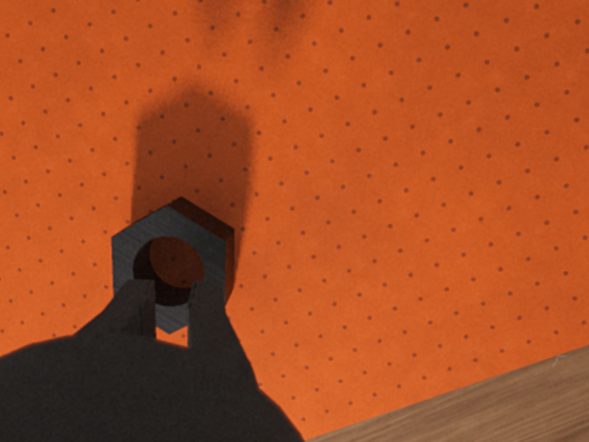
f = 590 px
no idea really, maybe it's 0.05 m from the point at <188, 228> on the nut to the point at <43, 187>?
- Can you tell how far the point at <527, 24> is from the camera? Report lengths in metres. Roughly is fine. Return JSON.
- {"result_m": 0.19}
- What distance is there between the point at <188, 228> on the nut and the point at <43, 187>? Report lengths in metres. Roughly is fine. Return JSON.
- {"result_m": 0.06}
